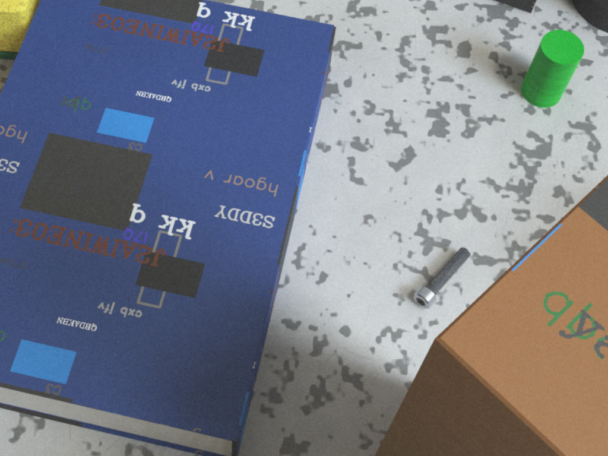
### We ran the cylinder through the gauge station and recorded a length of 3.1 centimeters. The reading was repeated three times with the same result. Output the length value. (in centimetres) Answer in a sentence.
The overall length of the cylinder works out to 3.1 centimetres.

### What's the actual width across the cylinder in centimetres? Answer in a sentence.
The width across the cylinder works out to 1.5 centimetres.

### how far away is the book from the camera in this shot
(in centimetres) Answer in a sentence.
The distance between the lens and the book is 32.9 centimetres.

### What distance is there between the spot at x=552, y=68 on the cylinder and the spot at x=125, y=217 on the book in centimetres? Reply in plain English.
Straight-line distance, the spot at x=552, y=68 on the cylinder to the spot at x=125, y=217 on the book: 16.6 centimetres.

